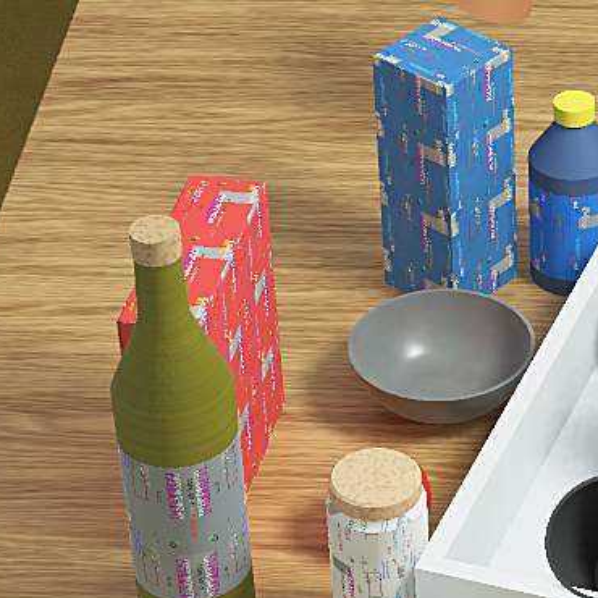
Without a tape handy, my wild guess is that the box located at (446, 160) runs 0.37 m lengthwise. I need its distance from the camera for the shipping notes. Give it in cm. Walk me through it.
Physical size ≈ 19.7 cm
Edge pixels: (440, 18), (455, 288)
Size in the image = √((455 − 440)² + (288 − 18)²) = 270 px
Focal length ≈ 2840 px
Distance from the camera = focal length × physical size / size in the image = 2840 × 19.7 / 270 = 207.2 cm
